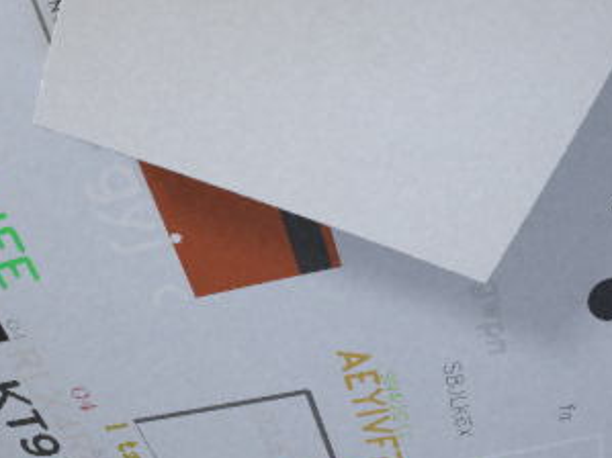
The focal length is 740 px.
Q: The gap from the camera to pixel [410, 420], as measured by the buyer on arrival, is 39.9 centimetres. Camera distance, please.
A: Depth: 39.9 centimetres.
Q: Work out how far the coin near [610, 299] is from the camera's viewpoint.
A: The depth is 35.1 centimetres.
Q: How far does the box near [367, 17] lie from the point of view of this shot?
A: 23.8 centimetres from the camera.
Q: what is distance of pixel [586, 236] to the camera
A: 33.6 centimetres from the camera.
